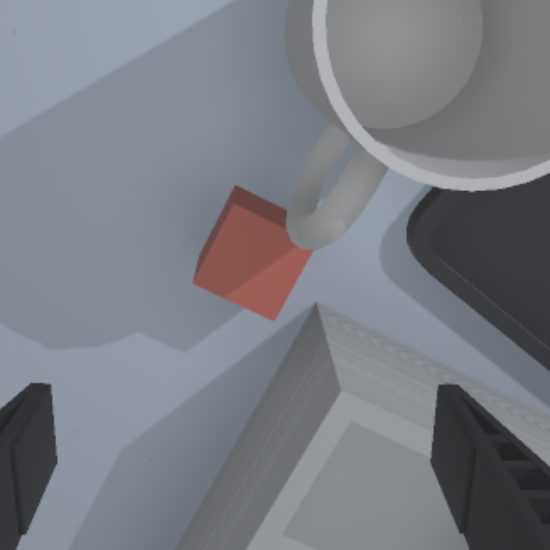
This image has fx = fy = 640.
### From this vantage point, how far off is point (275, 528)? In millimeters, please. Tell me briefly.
Approximately 221 millimeters.

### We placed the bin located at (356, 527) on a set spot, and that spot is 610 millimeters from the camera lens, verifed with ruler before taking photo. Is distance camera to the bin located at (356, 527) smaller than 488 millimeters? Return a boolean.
false

